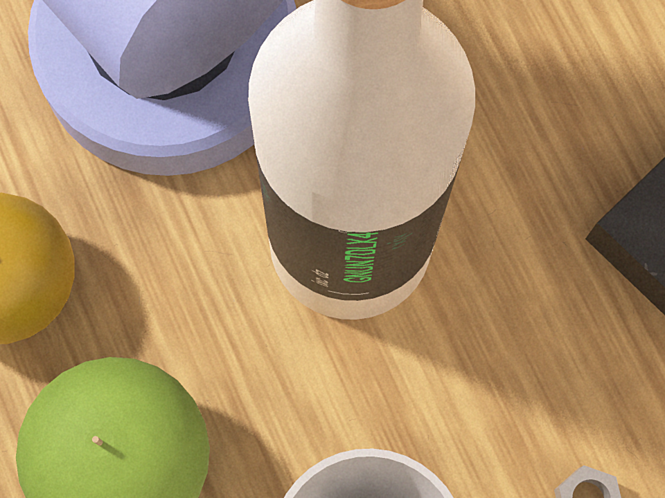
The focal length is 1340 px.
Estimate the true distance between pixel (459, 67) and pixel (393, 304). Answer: about 19.7 centimeters
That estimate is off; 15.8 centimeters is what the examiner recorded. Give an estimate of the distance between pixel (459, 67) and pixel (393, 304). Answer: 15.8 centimeters
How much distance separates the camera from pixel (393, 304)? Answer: about 49 centimeters
